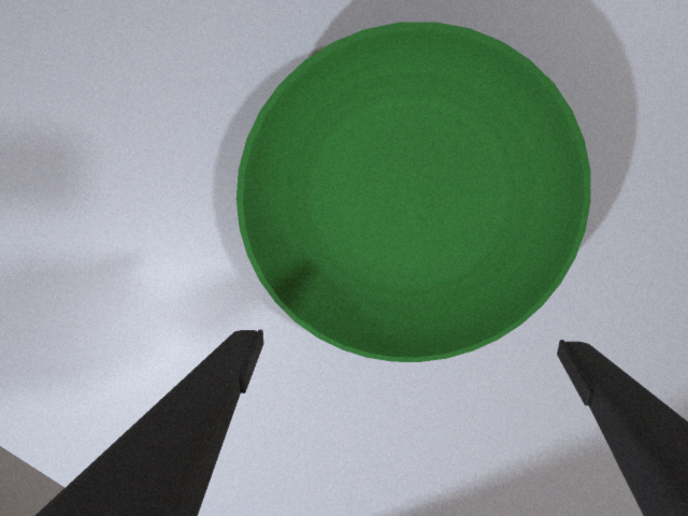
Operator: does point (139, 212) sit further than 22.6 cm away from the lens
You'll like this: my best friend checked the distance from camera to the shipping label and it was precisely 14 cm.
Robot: yes
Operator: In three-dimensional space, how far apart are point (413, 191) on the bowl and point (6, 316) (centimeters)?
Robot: Straight line: 24.3 cm.
